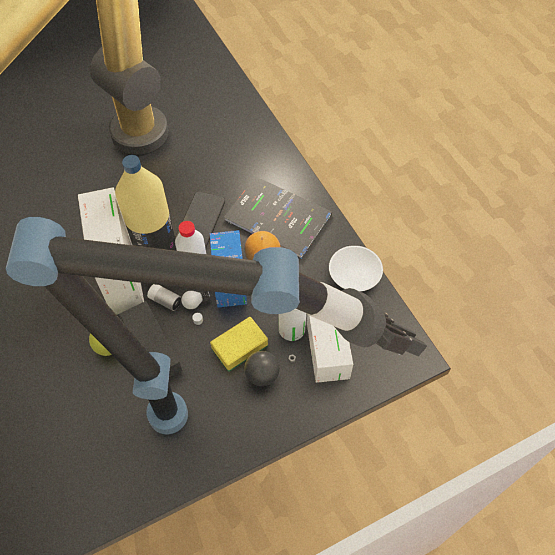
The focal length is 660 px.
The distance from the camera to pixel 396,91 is 281 centimetres.
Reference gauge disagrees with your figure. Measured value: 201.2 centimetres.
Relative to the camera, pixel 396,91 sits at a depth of 201.2 centimetres.
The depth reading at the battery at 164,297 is 95.6 centimetres.
